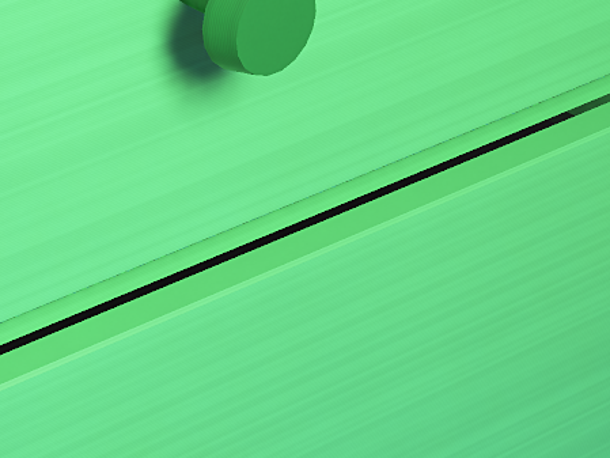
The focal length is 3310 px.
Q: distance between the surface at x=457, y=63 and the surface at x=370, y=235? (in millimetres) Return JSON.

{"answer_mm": 48}

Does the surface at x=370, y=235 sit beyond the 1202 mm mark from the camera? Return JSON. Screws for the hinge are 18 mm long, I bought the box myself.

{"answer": false}

